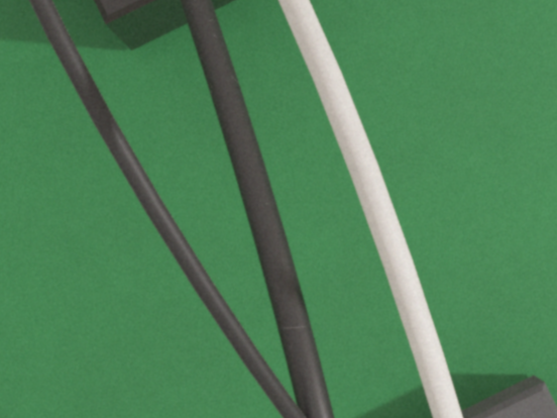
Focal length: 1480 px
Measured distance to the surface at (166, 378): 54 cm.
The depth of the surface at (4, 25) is 54 cm.
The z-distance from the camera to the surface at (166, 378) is 54 cm.
